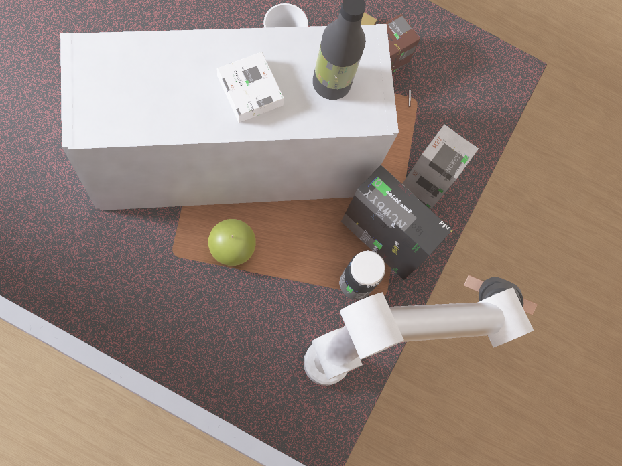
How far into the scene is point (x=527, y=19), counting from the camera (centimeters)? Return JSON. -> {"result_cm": 260}
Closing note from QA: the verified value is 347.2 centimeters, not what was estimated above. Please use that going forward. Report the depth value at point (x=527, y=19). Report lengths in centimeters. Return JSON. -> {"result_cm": 347.2}
